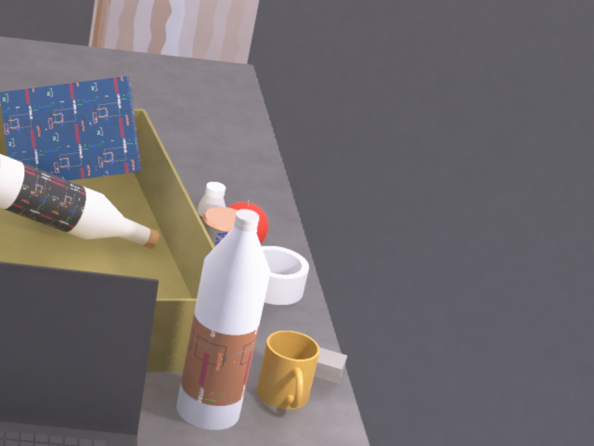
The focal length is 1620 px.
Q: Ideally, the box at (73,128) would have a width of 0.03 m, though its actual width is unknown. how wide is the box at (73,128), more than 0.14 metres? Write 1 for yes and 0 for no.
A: 1
